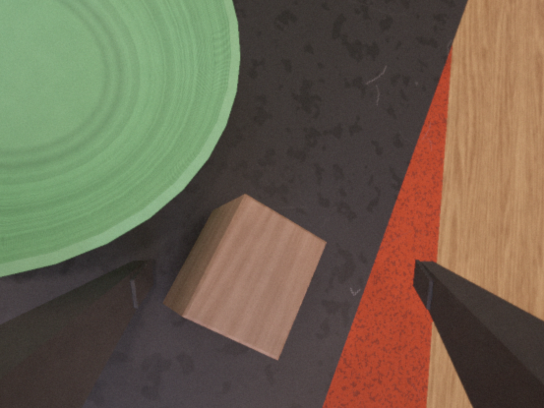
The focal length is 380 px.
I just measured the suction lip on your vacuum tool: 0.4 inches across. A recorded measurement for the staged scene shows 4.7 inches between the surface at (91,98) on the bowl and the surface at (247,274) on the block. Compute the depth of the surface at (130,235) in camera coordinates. 7.8 inches
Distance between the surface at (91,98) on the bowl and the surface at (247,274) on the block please 4.7 inches
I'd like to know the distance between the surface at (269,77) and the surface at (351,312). 6.2 inches
